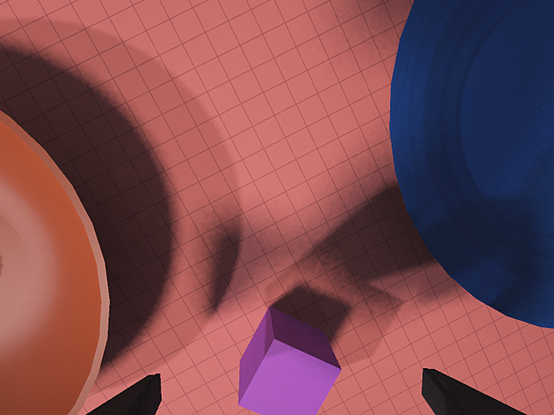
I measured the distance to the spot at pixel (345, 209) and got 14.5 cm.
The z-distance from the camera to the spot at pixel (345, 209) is 14.5 cm.
